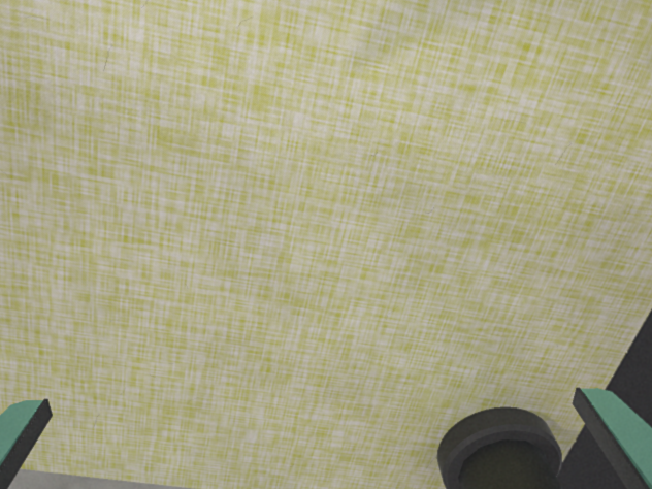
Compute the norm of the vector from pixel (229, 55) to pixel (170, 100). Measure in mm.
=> 40
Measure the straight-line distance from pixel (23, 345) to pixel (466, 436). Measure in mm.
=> 312
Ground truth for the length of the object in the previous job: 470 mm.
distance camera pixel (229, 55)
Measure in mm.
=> 273
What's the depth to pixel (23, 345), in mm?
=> 349
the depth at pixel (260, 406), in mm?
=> 381
